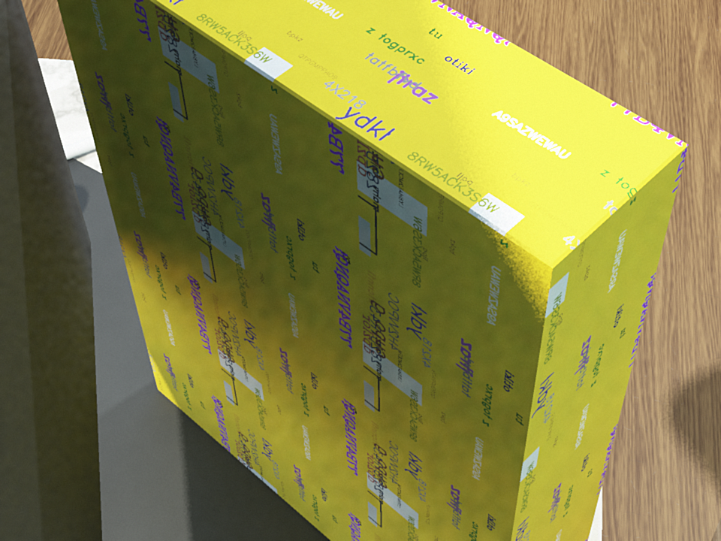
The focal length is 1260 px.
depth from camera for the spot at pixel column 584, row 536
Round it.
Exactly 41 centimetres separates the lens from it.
It's 41 centimetres away.

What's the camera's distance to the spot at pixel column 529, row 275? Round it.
The camera is 26 centimetres from the spot at pixel column 529, row 275.

